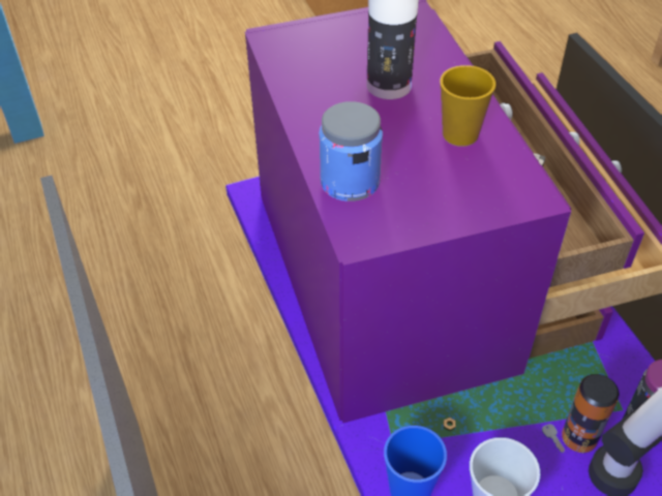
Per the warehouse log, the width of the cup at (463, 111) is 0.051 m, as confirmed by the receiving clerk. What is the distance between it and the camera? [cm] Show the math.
Physical size = 5.1 cm (from the question)
Edges: (440, 98), (486, 112)
Apparent size = √((486 - 440)² + (112 - 98)²) = 48 px
Focal length ≈ 850 px
Depth = focal length × physical size / apparent size = 850 × 5.1 / 48 = 90.3 cm
